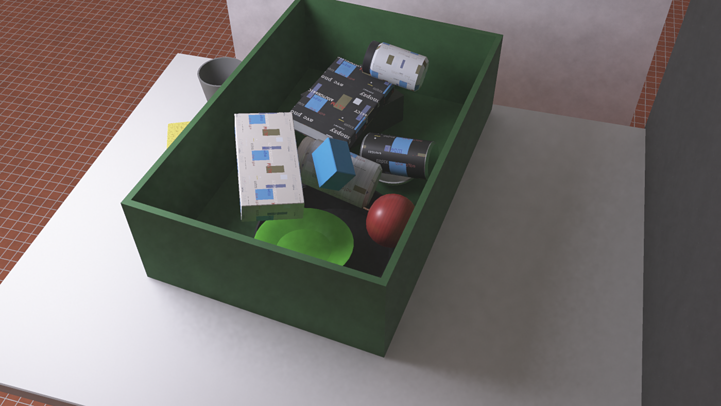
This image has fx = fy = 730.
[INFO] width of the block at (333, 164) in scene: 57 millimetres
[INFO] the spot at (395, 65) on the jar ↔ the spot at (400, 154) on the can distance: 168 millimetres
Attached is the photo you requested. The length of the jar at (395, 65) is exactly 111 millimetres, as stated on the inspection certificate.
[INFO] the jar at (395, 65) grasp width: 63 millimetres
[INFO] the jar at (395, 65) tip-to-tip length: 111 millimetres
